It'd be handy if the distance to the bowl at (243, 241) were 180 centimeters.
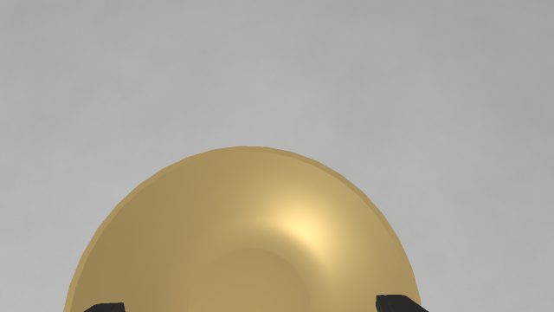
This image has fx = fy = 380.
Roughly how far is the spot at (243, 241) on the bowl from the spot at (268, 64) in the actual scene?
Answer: Roughly 12.7 centimeters in a straight line.
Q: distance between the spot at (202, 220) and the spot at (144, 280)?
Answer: My estimate is 4.2 centimeters.
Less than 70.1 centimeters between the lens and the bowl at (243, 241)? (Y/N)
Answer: Y
